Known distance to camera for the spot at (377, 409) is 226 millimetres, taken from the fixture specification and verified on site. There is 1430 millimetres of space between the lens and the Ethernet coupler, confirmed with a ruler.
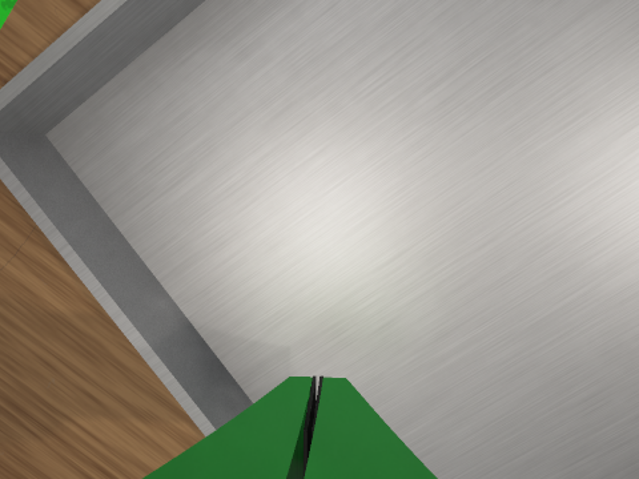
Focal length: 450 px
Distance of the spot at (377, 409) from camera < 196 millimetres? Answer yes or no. No.
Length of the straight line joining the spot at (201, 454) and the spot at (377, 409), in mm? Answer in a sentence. A string stretched from the spot at (201, 454) to the spot at (377, 409) would measure 119 millimetres.
